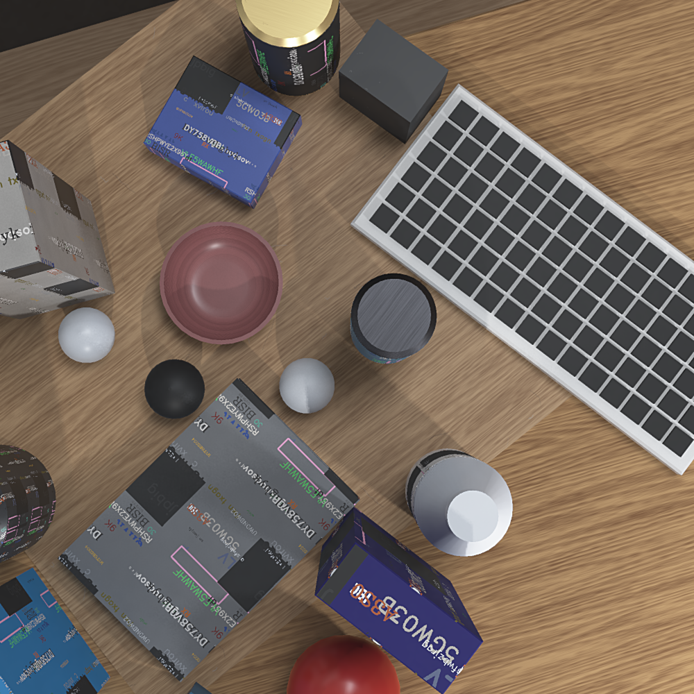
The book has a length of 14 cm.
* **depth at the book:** 59 cm
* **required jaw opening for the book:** 10 cm
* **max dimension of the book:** 14 cm
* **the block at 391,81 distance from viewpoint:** 56 cm
